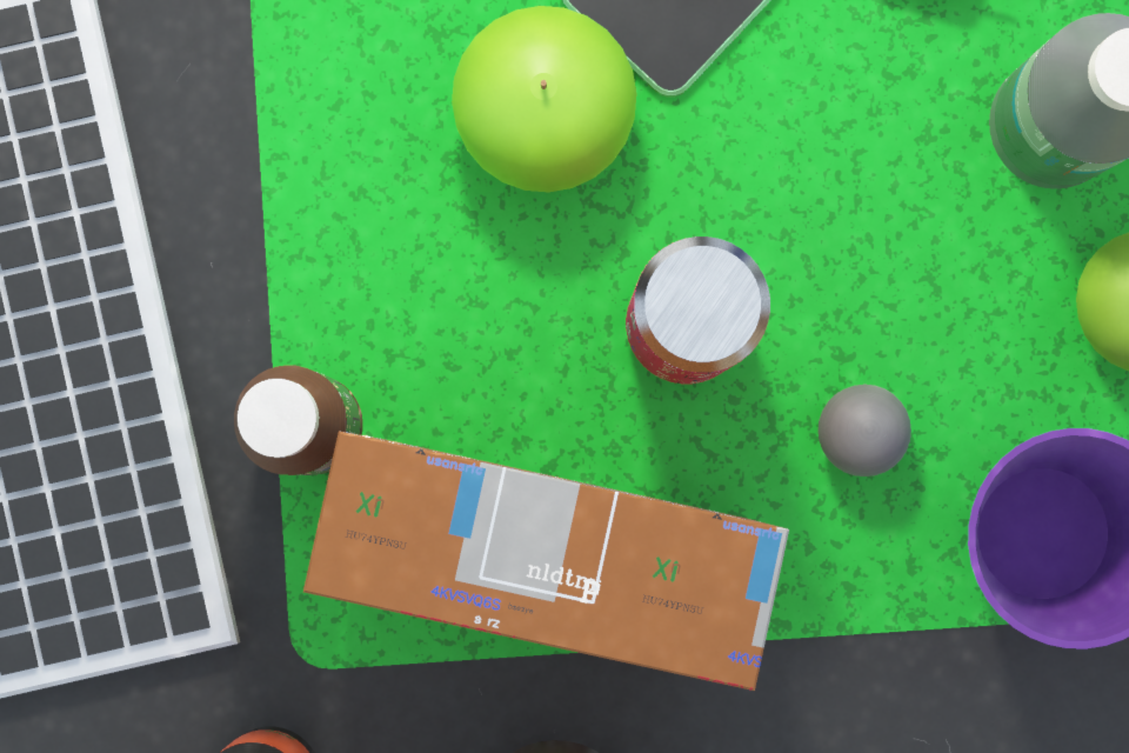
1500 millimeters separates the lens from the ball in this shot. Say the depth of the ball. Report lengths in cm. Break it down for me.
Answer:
Depth ≈ 150.0 cm, as given
Answer: 150.0 cm
